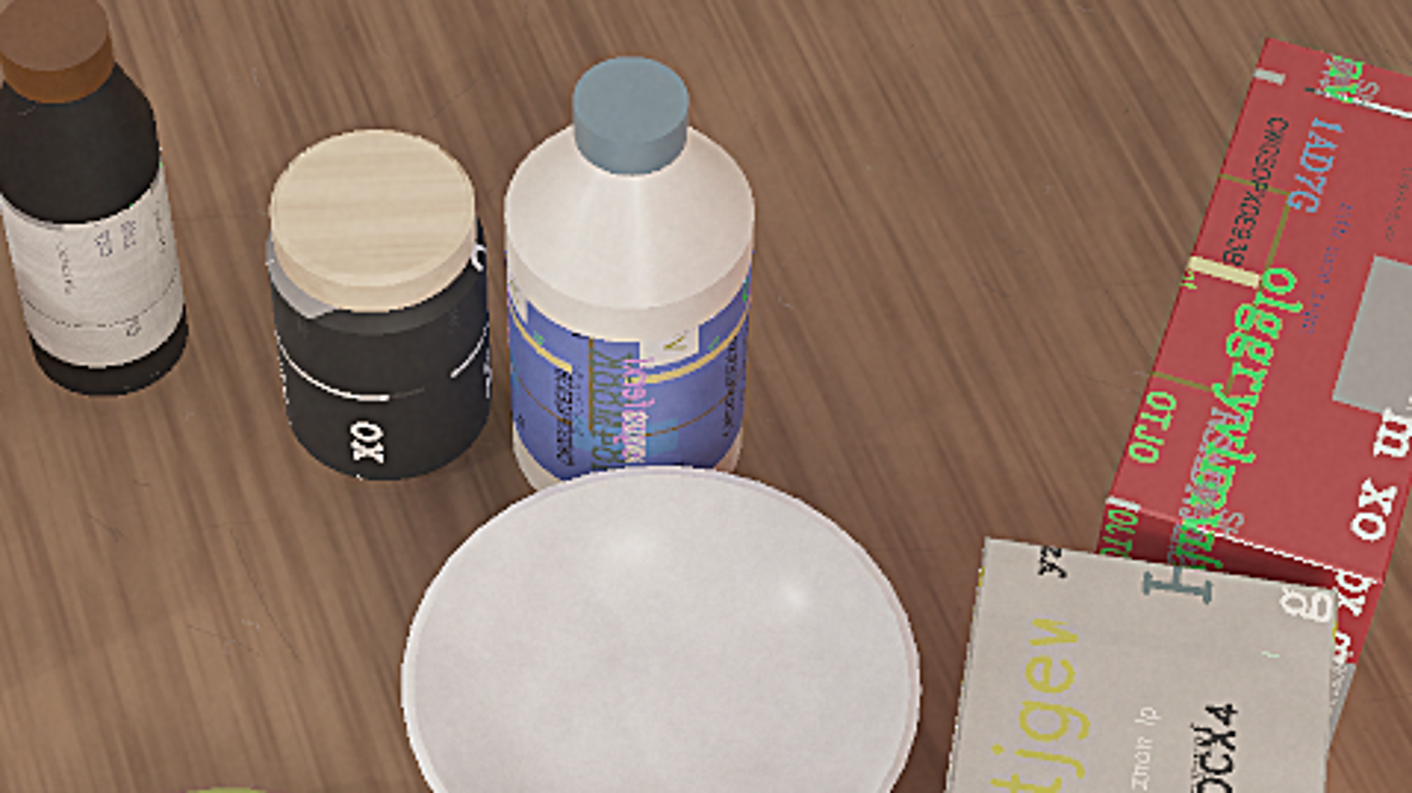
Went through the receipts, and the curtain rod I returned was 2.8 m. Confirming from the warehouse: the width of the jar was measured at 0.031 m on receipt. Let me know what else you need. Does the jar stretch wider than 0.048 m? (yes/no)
No
